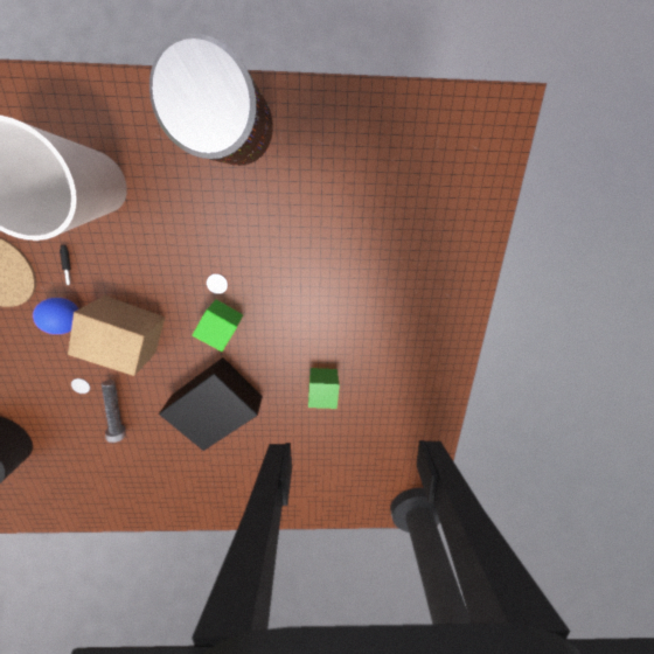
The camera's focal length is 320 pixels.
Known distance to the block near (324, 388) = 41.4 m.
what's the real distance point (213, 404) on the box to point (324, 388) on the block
14.2 centimetres

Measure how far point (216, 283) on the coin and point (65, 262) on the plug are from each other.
16.7 centimetres

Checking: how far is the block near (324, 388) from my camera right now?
About 41.4 centimetres, going by the photo. Is 41.4 m a typo?

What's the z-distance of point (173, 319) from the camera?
40.9 centimetres

